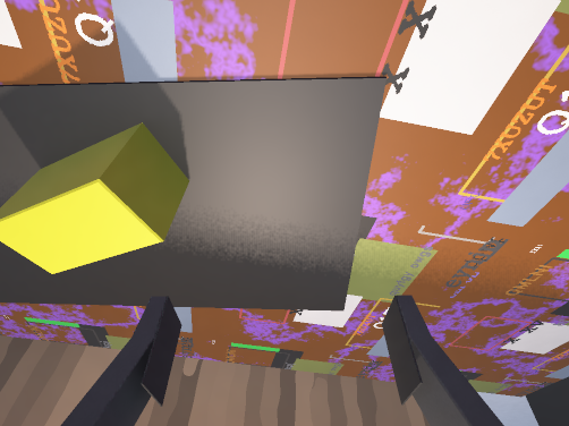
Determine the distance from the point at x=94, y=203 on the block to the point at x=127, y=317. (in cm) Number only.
27.8
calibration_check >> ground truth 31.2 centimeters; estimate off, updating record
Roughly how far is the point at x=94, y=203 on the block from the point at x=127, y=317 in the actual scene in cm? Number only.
31.2
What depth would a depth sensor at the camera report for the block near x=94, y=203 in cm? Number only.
18.7
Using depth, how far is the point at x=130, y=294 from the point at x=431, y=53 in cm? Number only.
39.4
